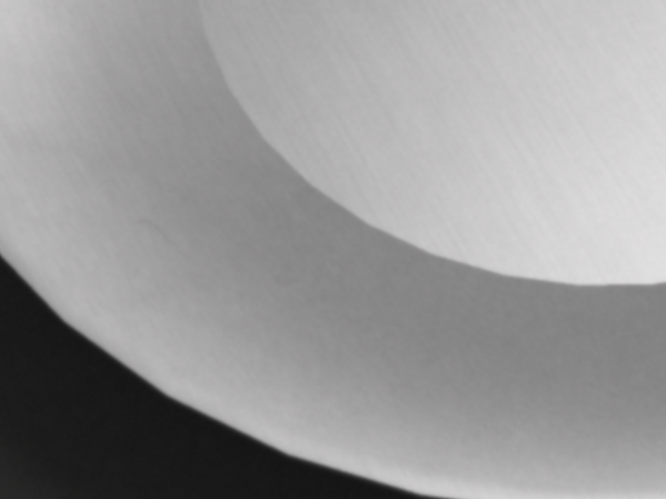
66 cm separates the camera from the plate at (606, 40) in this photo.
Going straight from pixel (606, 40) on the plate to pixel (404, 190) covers 4.5 cm.
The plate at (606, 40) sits 66 cm from the camera.
